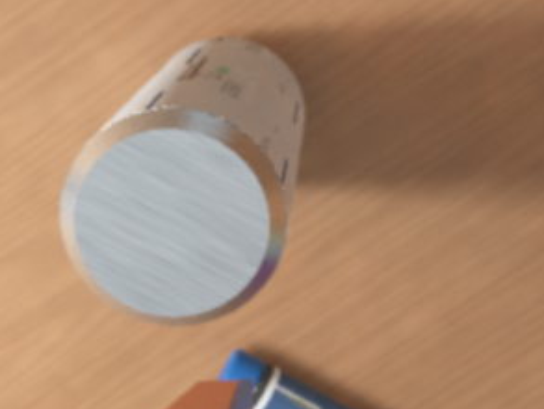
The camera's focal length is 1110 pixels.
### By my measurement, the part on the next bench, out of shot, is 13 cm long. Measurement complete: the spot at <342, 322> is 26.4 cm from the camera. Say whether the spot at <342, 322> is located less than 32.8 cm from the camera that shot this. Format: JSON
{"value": true}

